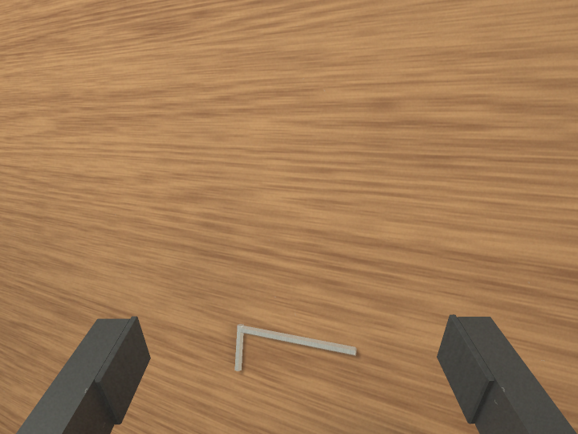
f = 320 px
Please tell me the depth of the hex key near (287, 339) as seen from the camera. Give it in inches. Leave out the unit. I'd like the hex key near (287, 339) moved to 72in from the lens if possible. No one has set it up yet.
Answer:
8.4
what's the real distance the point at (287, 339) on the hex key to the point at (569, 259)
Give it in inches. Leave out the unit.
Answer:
6.4
